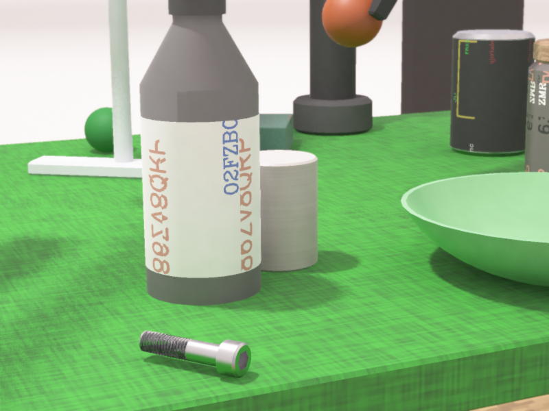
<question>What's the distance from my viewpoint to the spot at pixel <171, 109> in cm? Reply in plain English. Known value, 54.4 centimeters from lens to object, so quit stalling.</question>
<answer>The range from the camera to the spot at pixel <171, 109> is 54.4 centimeters.</answer>
